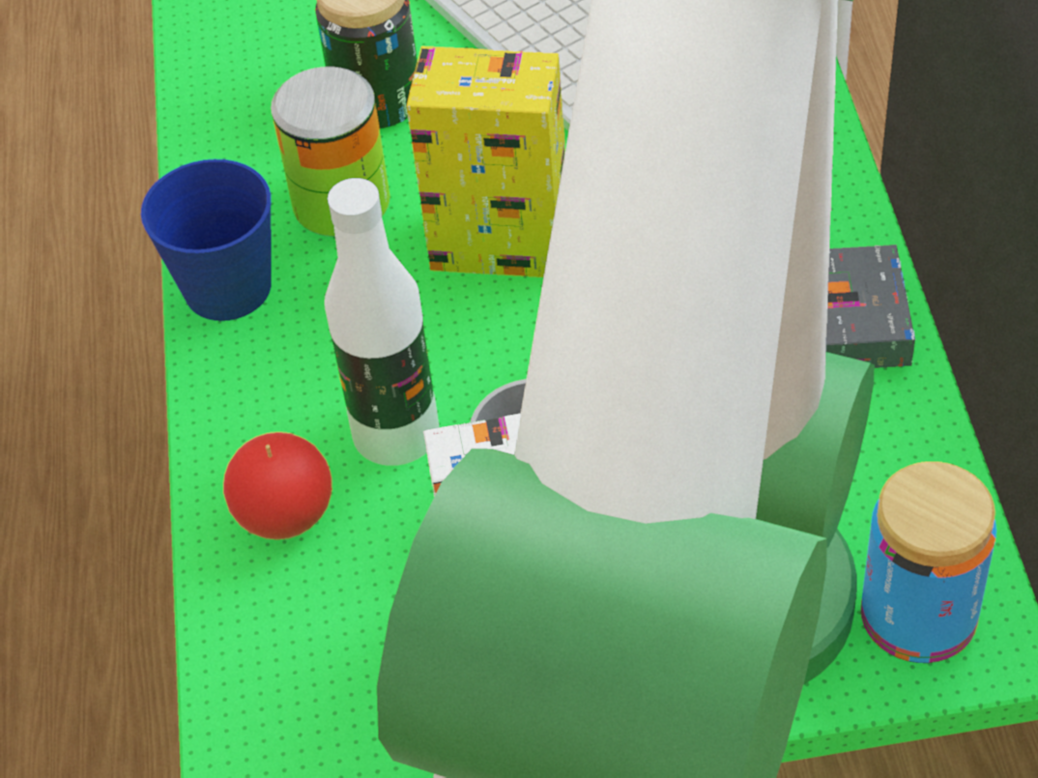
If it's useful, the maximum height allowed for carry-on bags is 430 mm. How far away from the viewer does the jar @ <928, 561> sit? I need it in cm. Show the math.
Real size ≈ 7.1 cm
Edge pixels: (867, 553), (988, 571)
Size in the image = √((988 - 867)² + (571 - 553)²) = 122 px
Focal length ≈ 2010 px
Distance from the camera = focal length × real size / size in the image = 2010 × 7.1 / 122 = 117.0 cm
